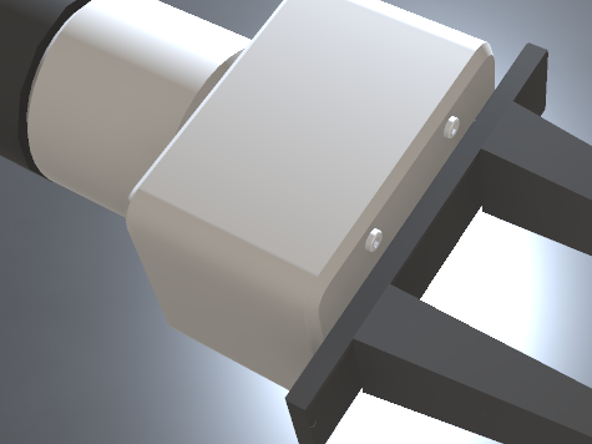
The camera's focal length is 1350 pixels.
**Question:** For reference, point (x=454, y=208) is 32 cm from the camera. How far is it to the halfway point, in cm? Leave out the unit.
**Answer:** 16

